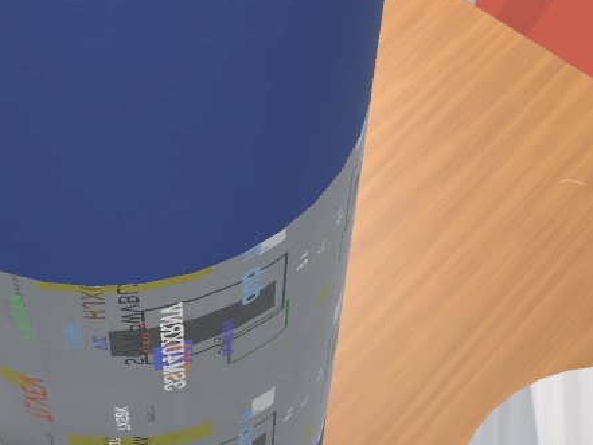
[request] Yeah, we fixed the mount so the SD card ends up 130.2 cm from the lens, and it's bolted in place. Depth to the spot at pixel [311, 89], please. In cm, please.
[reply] 20.1
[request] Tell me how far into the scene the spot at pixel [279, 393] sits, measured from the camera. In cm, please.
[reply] 27.5
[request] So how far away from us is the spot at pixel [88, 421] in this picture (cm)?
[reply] 25.8
